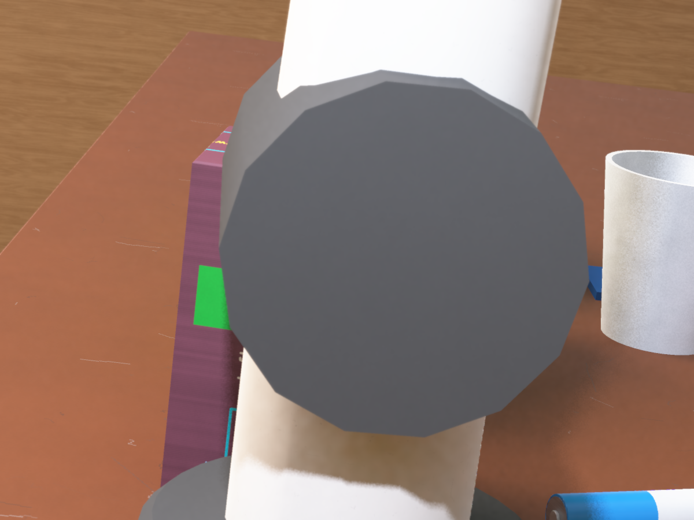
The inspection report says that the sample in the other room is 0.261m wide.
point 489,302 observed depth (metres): 0.445
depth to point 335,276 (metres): 0.44
